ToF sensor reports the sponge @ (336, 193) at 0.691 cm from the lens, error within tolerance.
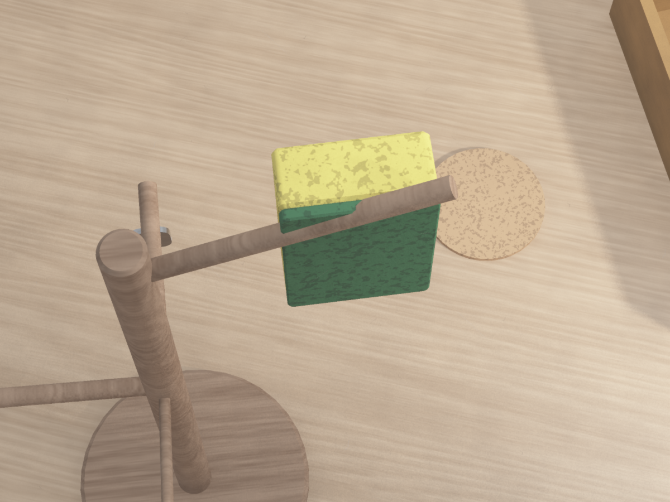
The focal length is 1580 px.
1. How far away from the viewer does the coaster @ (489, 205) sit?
about 1.168m
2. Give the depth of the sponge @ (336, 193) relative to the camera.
I think there's been a mix-up: it looks like 0.691m, not 0.691 cm.
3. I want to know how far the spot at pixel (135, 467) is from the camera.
about 1.082m
